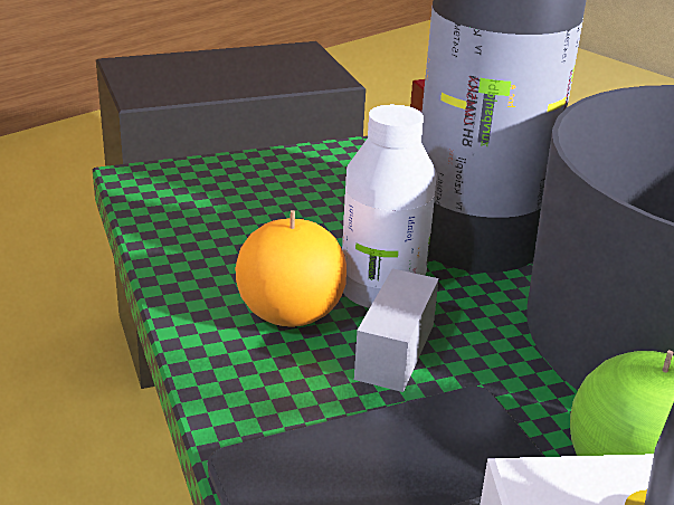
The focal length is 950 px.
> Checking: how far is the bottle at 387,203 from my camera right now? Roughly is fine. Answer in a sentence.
Seen from the camera, the bottle at 387,203 lies at a depth of 0.53 metres.
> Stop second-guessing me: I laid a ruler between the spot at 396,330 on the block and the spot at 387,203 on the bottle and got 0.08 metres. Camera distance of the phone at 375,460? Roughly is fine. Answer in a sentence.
In camera coordinates, the phone at 375,460 has a depth of 0.47 metres.
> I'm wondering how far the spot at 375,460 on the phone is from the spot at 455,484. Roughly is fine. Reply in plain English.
Straight-line distance, the spot at 375,460 on the phone to the spot at 455,484: 0.04 metres.
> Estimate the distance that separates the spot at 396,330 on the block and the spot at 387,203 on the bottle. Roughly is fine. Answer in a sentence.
Between the spot at 396,330 on the block and the spot at 387,203 on the bottle, the distance is 0.08 metres.
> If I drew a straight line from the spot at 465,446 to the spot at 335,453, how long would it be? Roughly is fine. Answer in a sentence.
The distance from the spot at 465,446 to the spot at 335,453 is 0.07 metres.
